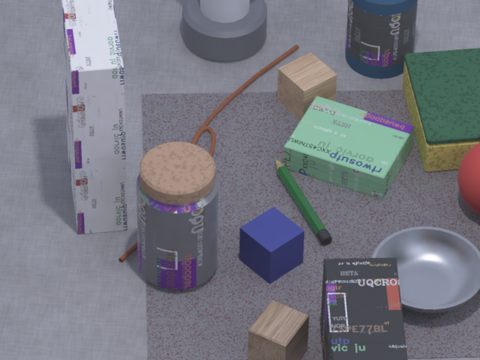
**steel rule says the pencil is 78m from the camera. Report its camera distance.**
It looks closer to 2.18m, so I'd double-check that 78m.

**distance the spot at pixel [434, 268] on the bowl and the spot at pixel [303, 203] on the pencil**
0.13m.

